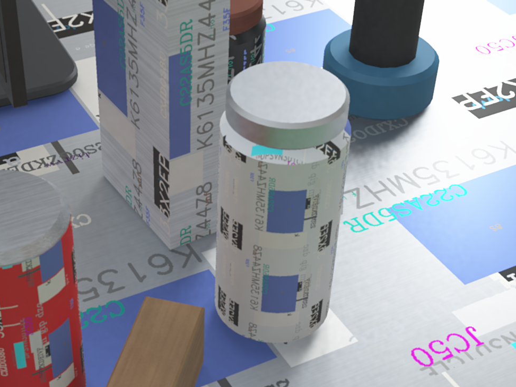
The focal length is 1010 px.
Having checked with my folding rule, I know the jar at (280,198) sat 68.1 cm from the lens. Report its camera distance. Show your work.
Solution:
Distance = 68.1 cm (your figure)
There's nothing to calculate: the depth is 68.1 cm.
